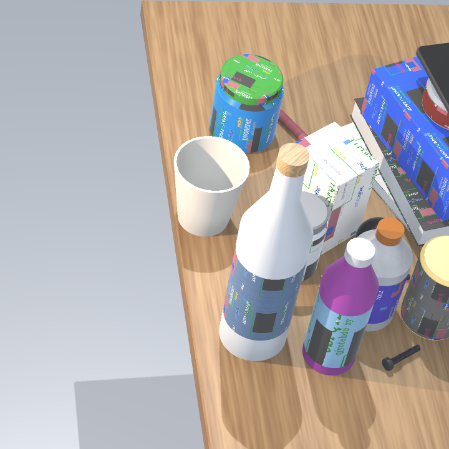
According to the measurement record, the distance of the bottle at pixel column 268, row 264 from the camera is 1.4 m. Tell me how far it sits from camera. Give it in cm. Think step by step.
Depth = 140.0 cm (as stated)
Answer: 140.0 cm
